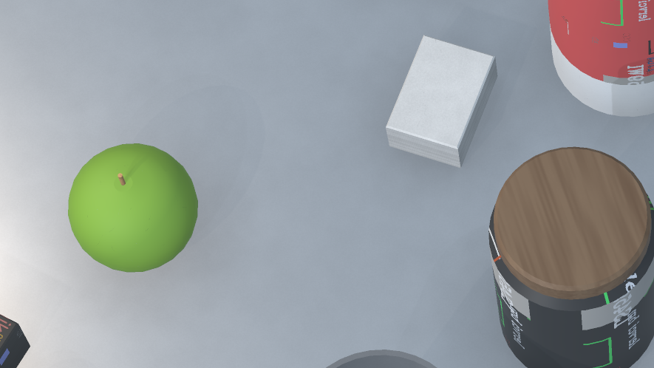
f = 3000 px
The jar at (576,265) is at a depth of 1.5 m.
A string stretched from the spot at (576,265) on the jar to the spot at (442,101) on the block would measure 0.2 m.
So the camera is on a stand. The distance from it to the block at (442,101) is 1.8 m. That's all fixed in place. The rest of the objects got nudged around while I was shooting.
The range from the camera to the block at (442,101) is 1.8 m.
